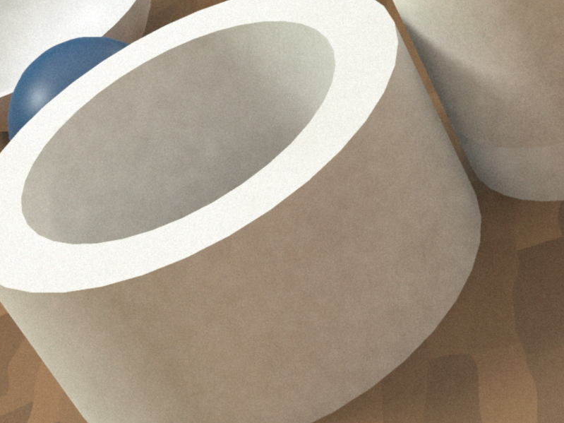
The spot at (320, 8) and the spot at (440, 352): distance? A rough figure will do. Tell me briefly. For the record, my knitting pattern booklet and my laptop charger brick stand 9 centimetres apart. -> Between the spot at (320, 8) and the spot at (440, 352), the distance is 8 centimetres.
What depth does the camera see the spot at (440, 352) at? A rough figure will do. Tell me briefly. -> The depth of the spot at (440, 352) is 30 centimetres.
